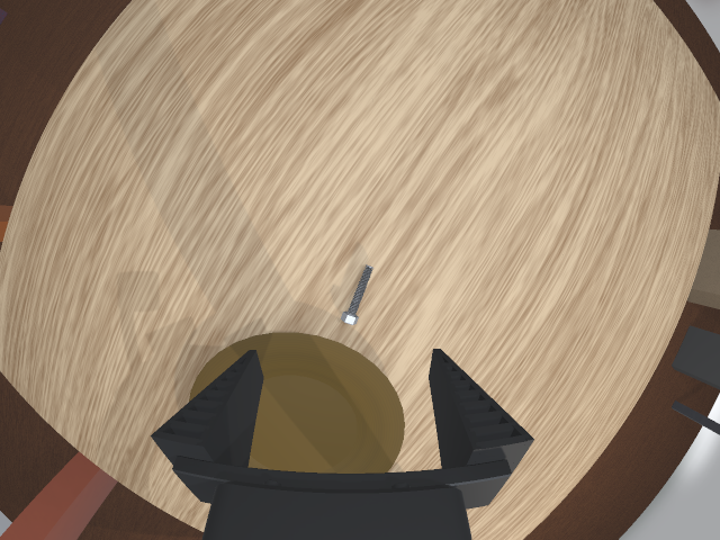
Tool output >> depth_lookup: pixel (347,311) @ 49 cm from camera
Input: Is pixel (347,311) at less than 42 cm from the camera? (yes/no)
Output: No
